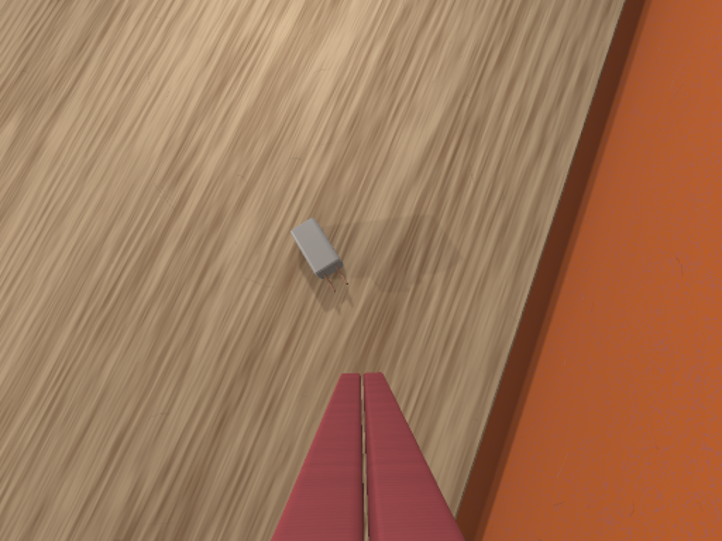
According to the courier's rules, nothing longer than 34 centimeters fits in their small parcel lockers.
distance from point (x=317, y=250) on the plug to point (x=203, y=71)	26 centimeters.
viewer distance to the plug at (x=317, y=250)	30 centimeters.
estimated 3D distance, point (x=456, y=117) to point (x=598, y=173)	14 centimeters.
